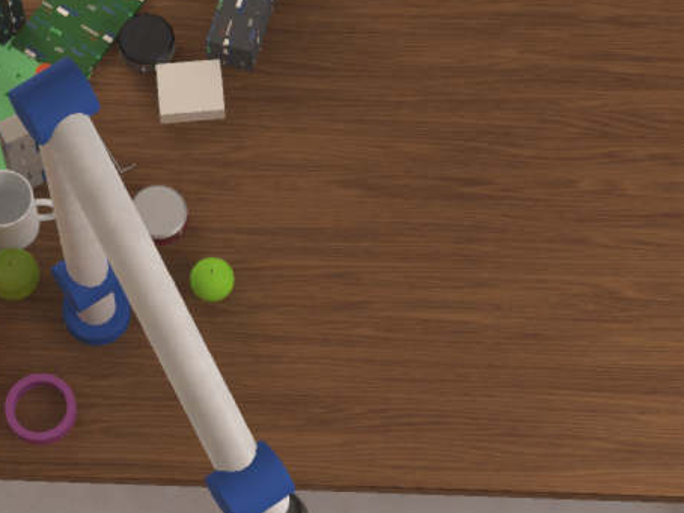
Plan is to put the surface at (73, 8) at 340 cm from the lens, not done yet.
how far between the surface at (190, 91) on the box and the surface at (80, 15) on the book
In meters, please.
Estimated: 0.22 metres.

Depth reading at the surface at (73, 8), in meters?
Roughly 3.59 metres from the viewpoint.

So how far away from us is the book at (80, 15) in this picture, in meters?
It's roughly 3.59 metres from the lens.

